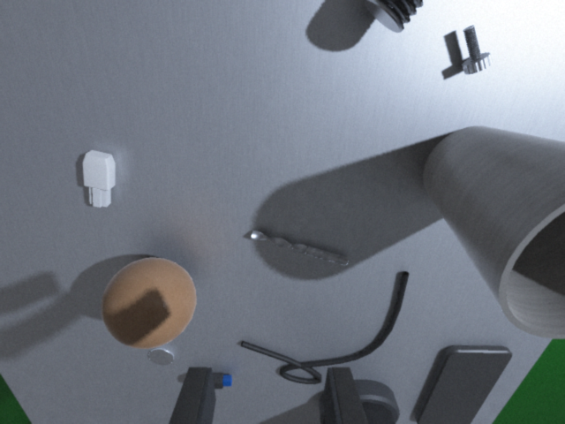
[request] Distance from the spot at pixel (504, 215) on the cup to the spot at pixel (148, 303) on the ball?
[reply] 20.7 cm
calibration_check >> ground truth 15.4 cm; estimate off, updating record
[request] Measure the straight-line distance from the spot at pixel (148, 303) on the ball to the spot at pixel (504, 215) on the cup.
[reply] 15.4 cm
